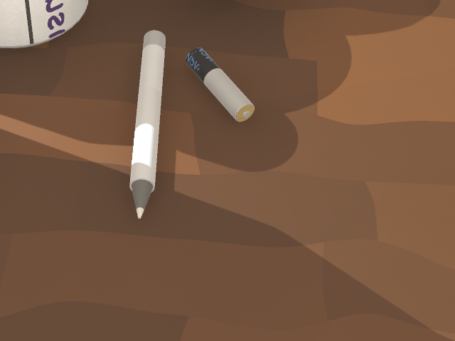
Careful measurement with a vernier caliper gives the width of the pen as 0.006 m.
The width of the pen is 0.006 m.
